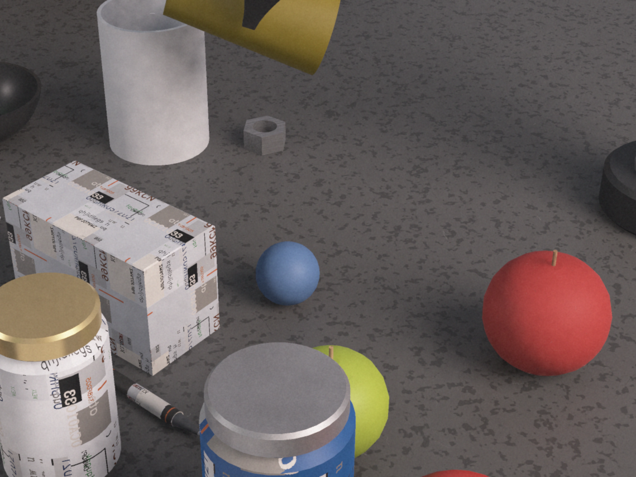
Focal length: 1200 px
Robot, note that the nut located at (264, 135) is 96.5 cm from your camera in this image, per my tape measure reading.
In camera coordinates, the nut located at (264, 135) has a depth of 96.5 cm.
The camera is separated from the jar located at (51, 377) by 60.9 cm.
